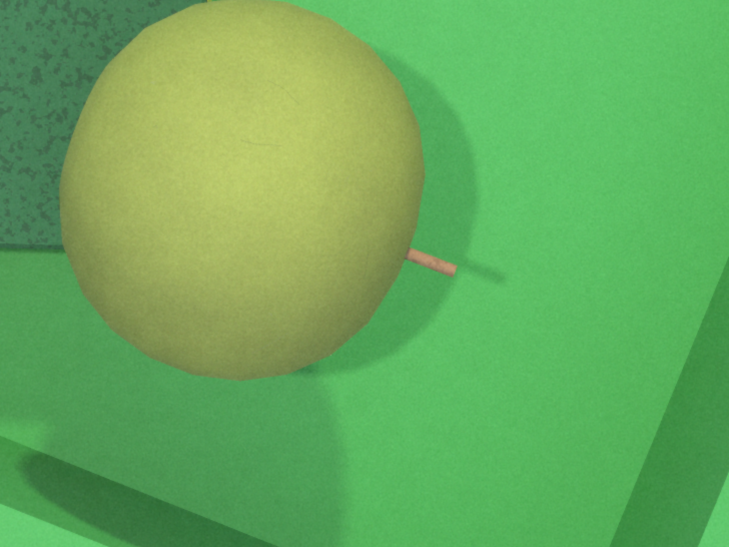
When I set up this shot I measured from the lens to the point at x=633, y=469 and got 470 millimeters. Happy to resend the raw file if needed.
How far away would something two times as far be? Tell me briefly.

That comes to 940 millimeters.

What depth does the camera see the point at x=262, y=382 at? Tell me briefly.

Relative to the camera, the point at x=262, y=382 sits at a depth of 465 millimeters.

